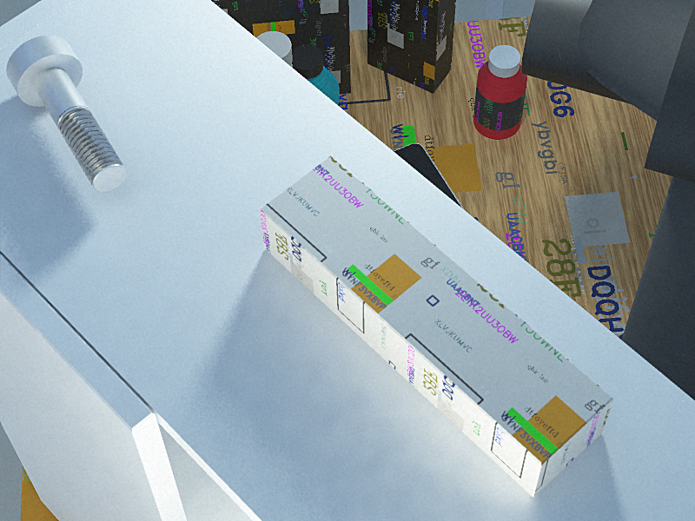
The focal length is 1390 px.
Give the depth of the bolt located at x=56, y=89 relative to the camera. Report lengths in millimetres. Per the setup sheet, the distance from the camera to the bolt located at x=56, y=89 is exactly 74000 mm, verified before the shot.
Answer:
74000 mm can't be right. It looks like about 743 mm.
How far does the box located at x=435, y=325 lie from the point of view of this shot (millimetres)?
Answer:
651 mm
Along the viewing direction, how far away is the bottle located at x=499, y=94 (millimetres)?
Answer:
1346 mm
